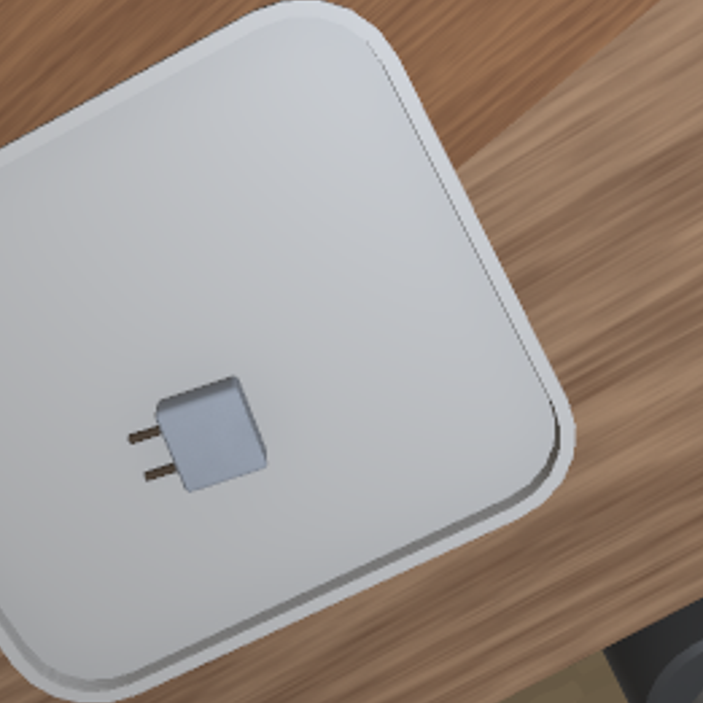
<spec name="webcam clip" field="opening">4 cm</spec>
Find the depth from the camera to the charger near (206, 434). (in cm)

about 42.5 cm

